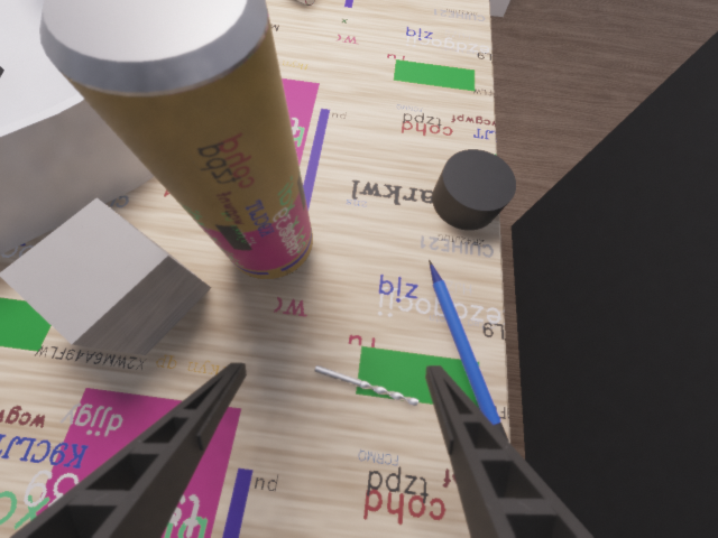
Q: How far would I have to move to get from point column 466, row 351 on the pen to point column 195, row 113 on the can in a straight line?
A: about 16.2 cm
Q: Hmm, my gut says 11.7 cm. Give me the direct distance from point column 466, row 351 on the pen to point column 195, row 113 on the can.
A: about 16.2 cm
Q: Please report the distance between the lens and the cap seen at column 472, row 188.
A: about 18.9 cm
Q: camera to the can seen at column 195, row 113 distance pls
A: about 7.4 cm
